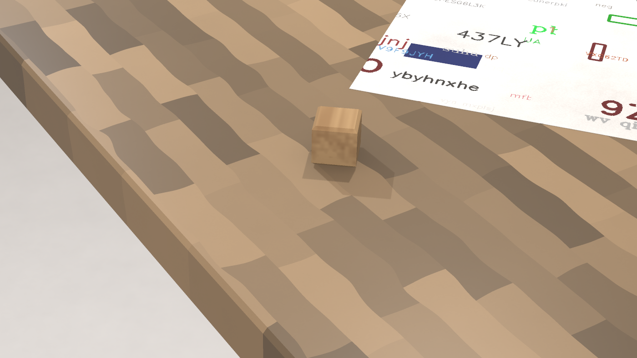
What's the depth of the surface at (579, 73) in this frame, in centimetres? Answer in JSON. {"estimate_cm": 61.1}
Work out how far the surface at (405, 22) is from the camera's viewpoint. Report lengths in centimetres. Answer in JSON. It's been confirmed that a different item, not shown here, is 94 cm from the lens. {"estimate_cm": 65.5}
